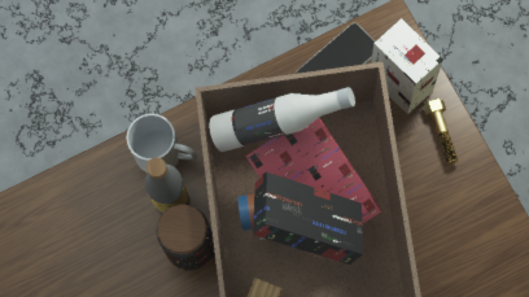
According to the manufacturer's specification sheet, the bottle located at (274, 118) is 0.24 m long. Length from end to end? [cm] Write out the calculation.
True span ≈ 24.0 cm, as given
Answer: 24.0 cm
